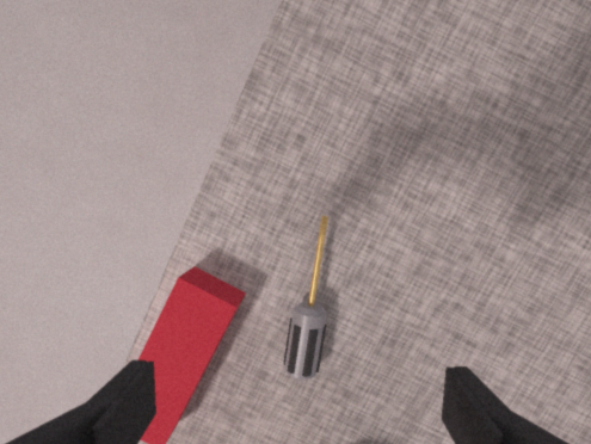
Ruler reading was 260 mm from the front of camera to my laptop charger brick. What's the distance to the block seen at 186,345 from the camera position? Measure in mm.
Around 197 mm.
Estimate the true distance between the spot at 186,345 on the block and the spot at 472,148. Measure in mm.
Around 188 mm.
